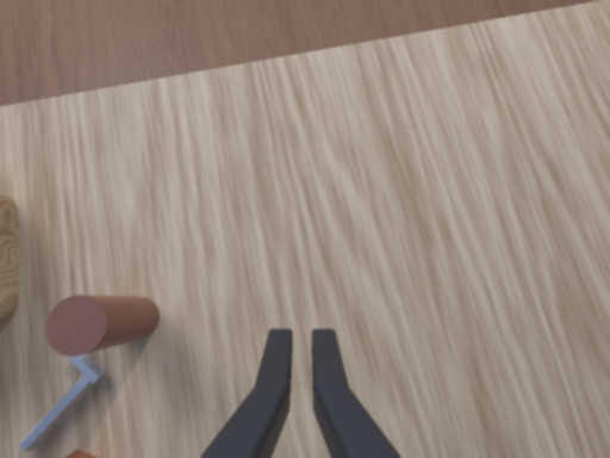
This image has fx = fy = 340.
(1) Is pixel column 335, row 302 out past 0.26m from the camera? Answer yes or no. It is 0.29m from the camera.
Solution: yes
